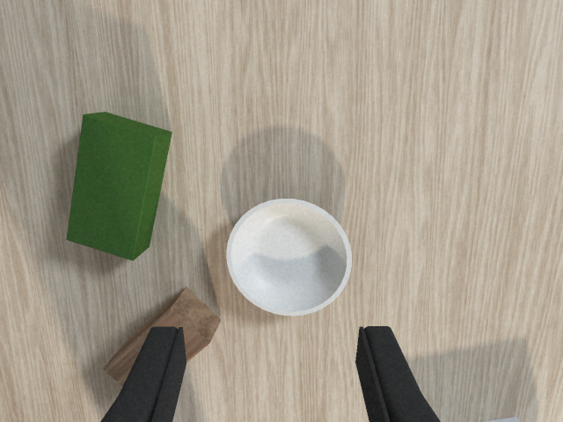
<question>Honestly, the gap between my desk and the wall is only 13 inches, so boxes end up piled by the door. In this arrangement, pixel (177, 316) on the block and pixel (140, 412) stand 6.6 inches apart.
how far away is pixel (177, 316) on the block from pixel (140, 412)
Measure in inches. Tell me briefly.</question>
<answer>Straight-line distance, pixel (177, 316) on the block to pixel (140, 412): 6.6 inches.</answer>
